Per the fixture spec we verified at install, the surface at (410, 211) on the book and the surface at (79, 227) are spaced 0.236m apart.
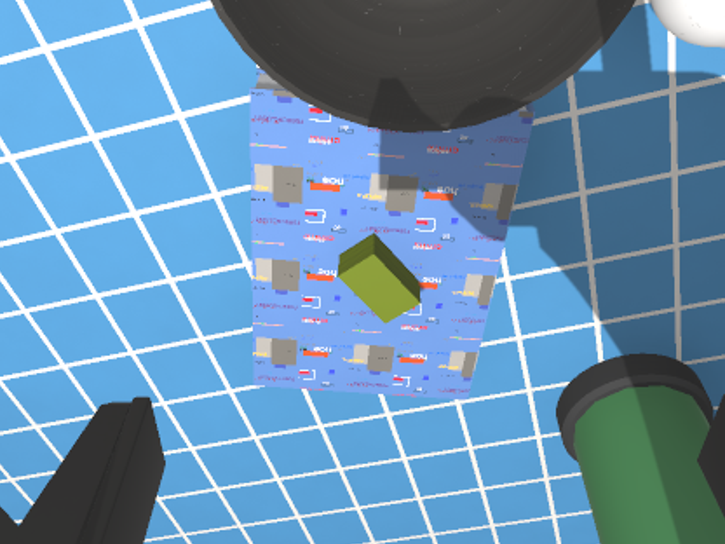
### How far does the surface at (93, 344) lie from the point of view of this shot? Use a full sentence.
The surface at (93, 344) is at a depth of 0.568m.

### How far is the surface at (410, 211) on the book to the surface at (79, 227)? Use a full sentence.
The straight-line distance between the surface at (410, 211) on the book and the surface at (79, 227) is 0.236m.

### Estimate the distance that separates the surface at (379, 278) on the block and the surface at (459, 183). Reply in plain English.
Straight-line distance, the surface at (379, 278) on the block to the surface at (459, 183): 0.079m.

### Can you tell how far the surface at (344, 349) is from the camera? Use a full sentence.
In camera coordinates, the surface at (344, 349) has a depth of 0.524m.

